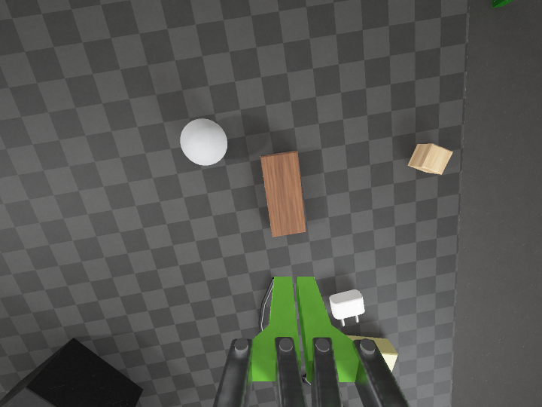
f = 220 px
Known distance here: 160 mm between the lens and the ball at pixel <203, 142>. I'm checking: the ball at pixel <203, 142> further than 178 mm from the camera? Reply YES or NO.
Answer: NO.
